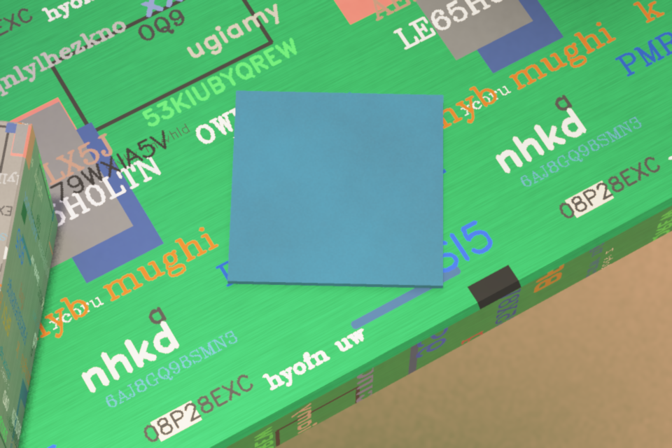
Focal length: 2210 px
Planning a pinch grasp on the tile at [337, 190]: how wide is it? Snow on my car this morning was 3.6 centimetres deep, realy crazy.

About 7.2 centimetres

